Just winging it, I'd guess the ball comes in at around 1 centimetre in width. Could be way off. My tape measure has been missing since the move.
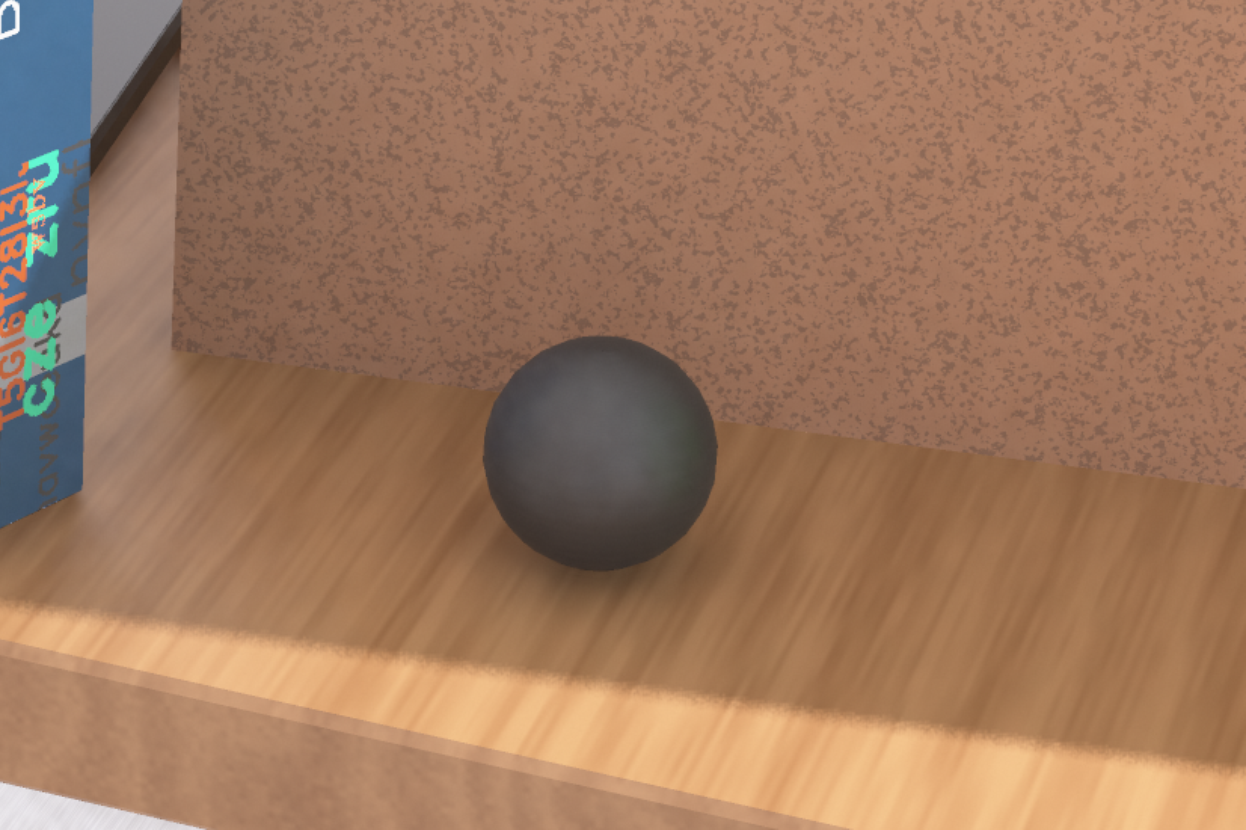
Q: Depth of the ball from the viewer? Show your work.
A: Real size ≈ 4.2 cm
Edges: (495, 400), (704, 505)
Apparent size = sqrt((704 - 495)^2 + (505 - 400)^2) = 234 px
Focal length ≈ 4930 px
Distance = focal length * real size / apparent size = 4930 * 4.2 / 234 = 88.5 cm
